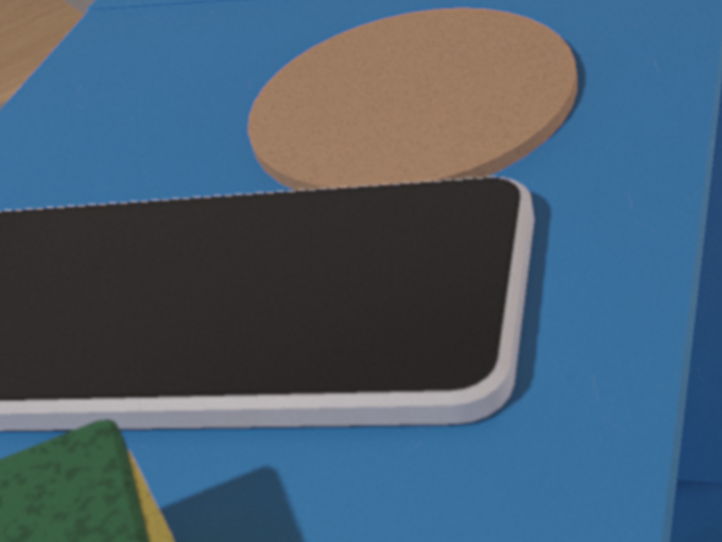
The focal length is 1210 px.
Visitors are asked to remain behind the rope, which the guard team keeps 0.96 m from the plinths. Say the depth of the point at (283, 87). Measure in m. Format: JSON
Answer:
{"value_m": 0.336}
